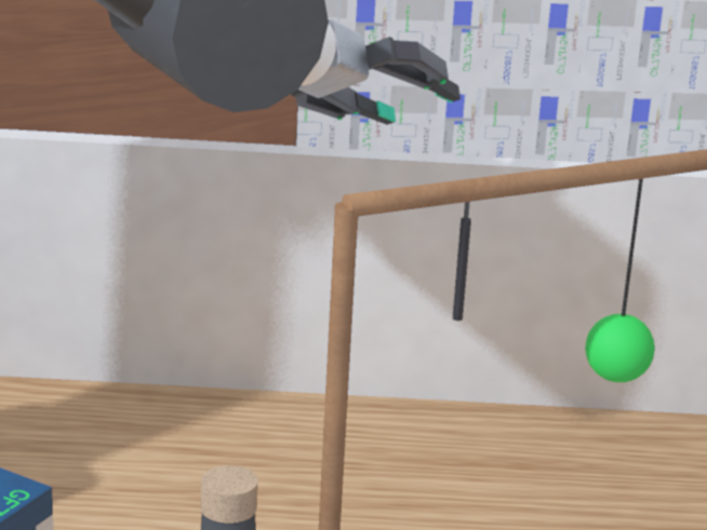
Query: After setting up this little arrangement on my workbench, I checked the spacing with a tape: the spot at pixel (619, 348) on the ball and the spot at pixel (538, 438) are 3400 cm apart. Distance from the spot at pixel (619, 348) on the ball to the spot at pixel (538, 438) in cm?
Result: 3400 cm can't be right. It looks like about 48.8 cm.
